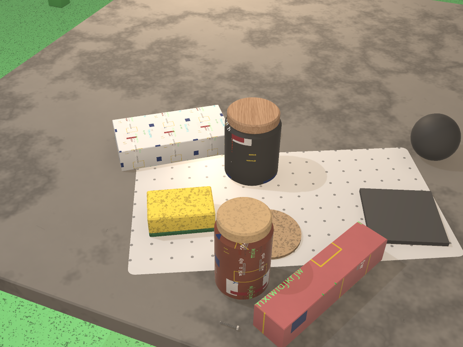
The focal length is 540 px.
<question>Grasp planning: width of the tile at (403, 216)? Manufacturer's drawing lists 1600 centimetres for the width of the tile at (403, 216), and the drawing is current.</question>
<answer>That 1600 centimetres doesn't fit this picture. I'd estimate 10.3 centimetres.</answer>
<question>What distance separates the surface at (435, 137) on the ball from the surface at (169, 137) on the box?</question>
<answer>around 39.2 centimetres</answer>
